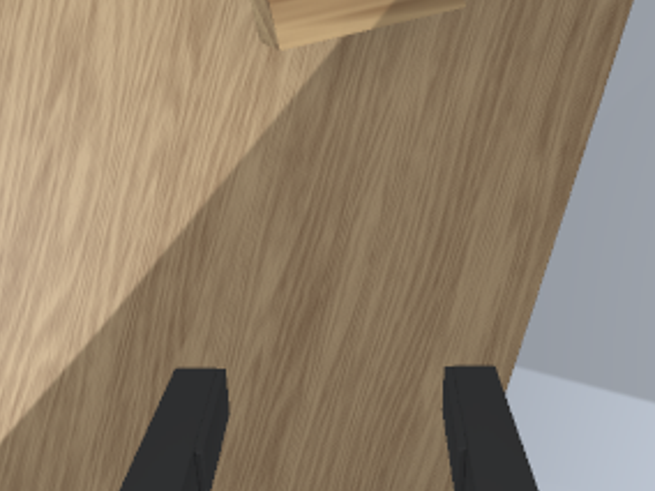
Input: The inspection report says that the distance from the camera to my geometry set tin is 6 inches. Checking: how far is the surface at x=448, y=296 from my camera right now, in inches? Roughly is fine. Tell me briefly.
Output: It's 14 inches away.
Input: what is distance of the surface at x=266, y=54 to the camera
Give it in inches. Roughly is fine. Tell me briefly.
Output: 12 inches or so.
